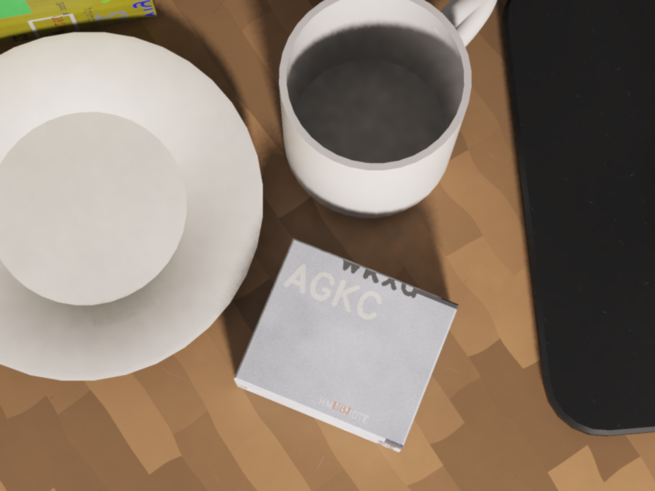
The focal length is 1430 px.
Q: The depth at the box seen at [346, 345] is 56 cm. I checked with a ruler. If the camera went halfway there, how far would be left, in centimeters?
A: 28 cm.
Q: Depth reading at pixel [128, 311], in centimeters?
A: Roughly 58.2 cm.
